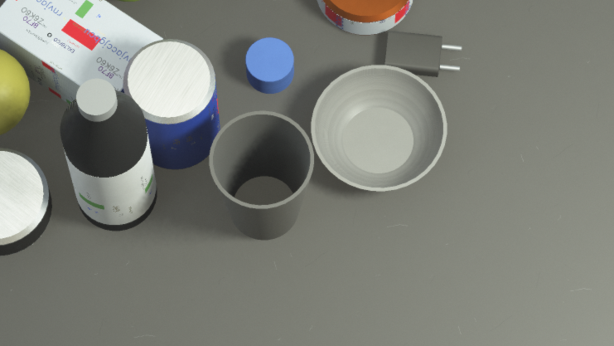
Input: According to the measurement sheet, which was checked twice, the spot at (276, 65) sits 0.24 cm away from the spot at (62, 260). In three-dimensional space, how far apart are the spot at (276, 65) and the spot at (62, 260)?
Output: Roughly 0.24 m. The 0.24 cm figure must have the wrong number or unit.
